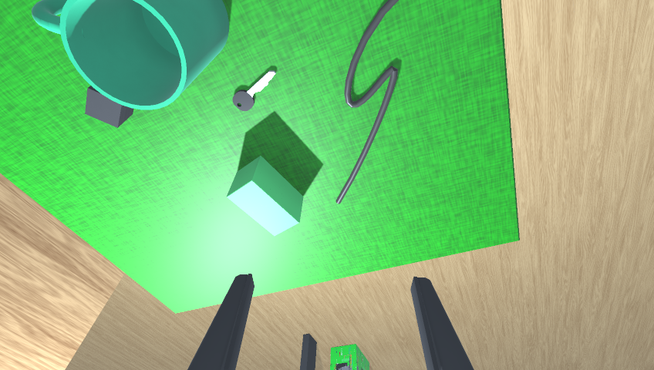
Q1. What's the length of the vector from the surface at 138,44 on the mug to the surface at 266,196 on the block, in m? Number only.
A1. 0.165

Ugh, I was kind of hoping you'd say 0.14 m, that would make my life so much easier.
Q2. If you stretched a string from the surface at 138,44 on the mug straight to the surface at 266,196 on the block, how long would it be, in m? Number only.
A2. 0.165

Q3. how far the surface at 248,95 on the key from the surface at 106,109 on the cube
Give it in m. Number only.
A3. 0.125

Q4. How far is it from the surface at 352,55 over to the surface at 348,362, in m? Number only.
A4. 2.56

